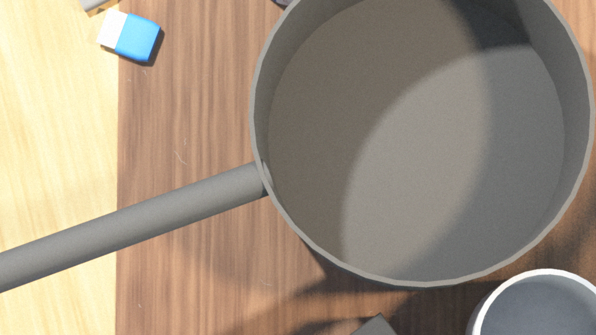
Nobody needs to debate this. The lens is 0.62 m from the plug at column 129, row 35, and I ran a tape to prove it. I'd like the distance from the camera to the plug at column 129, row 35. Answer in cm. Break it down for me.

Distance = 62.0 cm (given)
So the depth is 62.0 cm.
